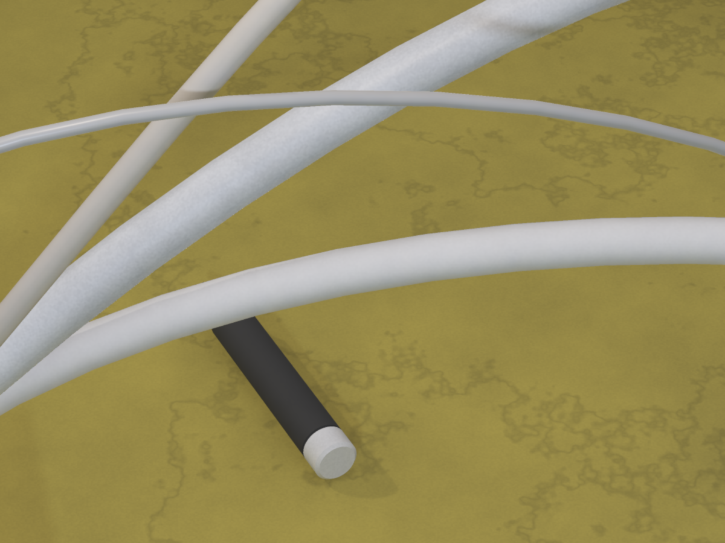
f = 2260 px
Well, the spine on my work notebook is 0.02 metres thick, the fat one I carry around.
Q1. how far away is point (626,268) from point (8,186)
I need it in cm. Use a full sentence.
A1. Measured in 3D, the distance from point (8,186) to point (626,268) is 22.1 centimetres.

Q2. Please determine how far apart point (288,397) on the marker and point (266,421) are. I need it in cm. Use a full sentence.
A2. Measured point to point, point (288,397) on the marker and point (266,421) are 1.6 centimetres apart.

